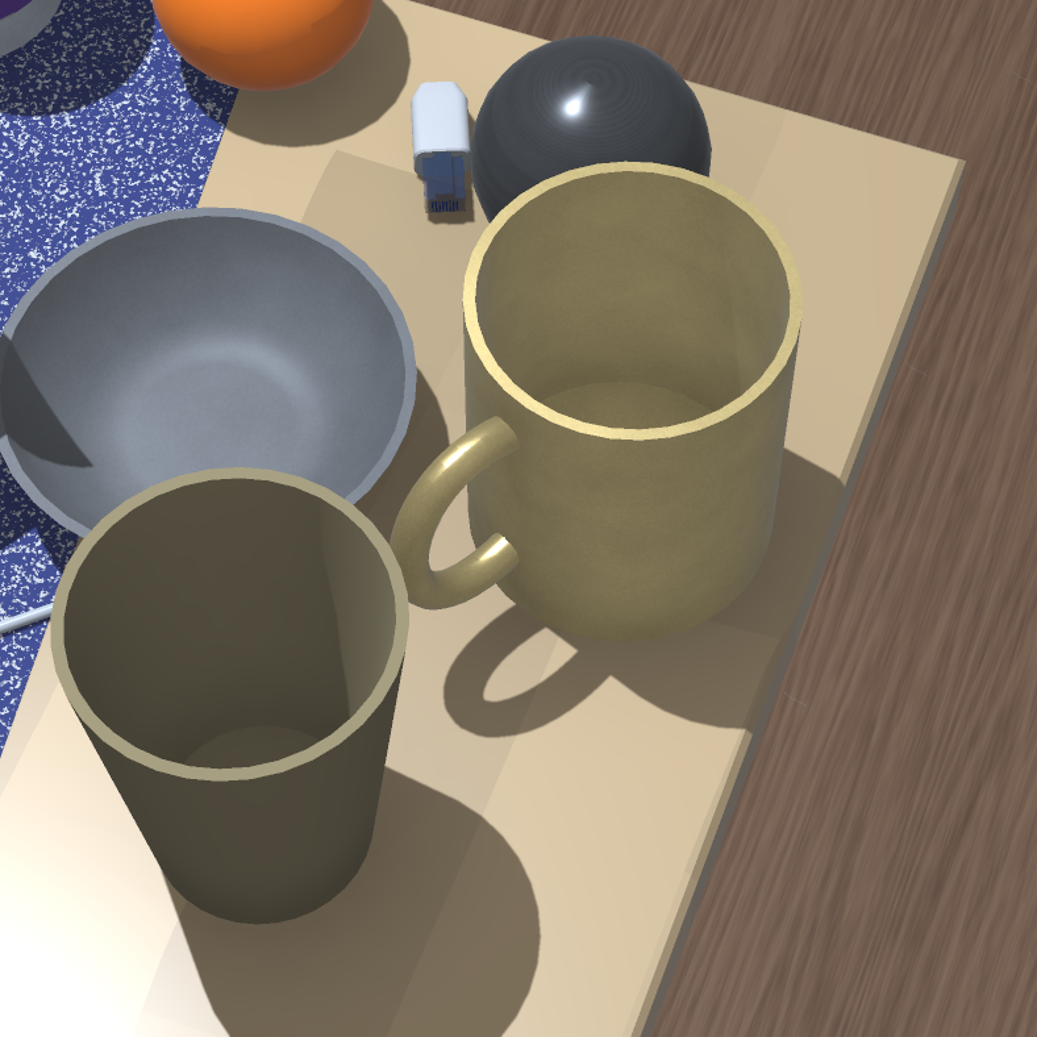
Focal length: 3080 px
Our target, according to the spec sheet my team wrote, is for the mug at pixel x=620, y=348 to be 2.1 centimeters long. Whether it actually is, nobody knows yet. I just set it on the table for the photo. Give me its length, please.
About 12.6 centimeters

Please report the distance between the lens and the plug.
About 88 centimeters

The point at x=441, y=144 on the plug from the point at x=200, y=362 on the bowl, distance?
About 9.6 centimeters

